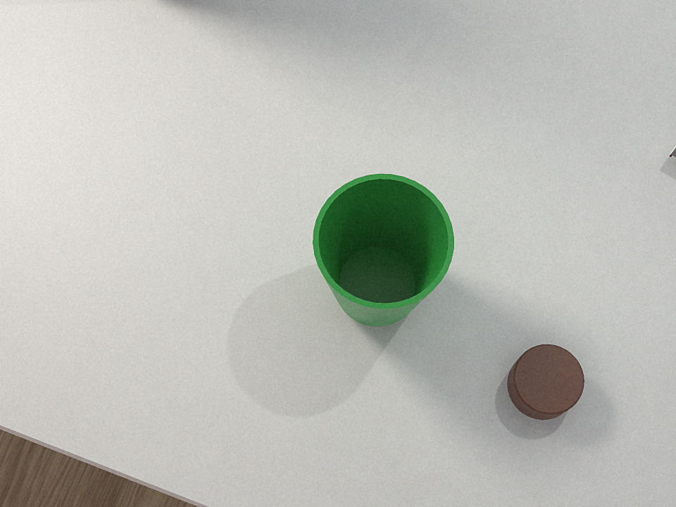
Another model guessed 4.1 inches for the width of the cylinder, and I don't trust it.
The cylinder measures 1.7 inches across.
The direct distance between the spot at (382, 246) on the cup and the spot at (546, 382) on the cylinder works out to 4.9 inches.
